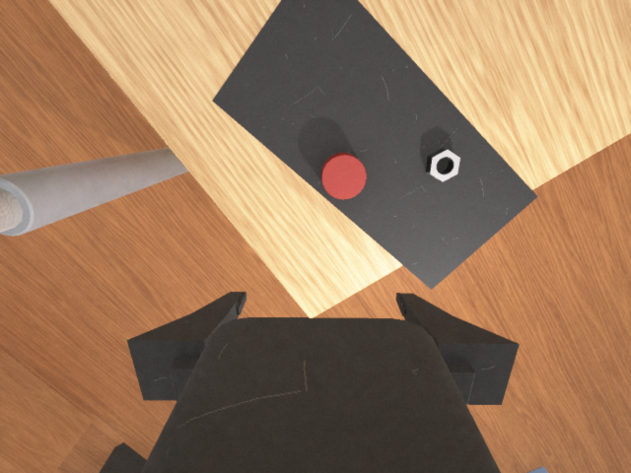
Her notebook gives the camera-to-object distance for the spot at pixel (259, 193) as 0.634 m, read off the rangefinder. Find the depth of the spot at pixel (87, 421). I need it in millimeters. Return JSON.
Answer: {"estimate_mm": 2071}
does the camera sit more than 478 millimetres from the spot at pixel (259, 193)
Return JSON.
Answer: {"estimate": true}
